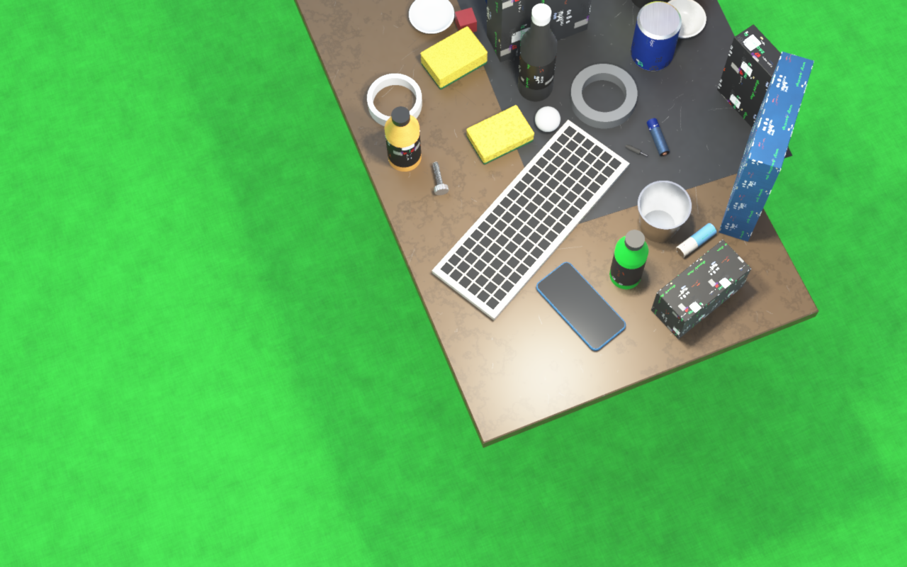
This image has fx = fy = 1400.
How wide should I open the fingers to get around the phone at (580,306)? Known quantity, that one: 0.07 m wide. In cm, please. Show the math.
Actual size = 7.0 cm (given)
So the width is 7.0 cm.
